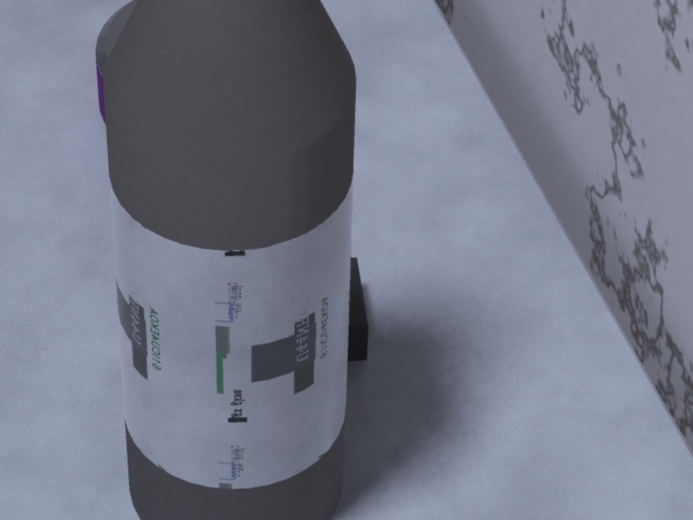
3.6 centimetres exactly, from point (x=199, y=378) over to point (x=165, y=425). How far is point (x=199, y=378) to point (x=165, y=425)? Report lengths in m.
0.036
